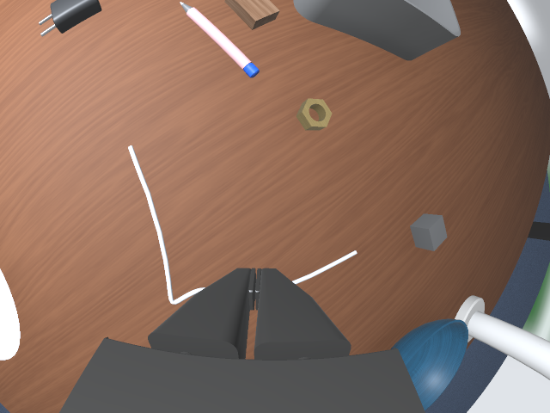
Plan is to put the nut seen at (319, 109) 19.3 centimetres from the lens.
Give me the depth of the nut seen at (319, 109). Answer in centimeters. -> 21.4
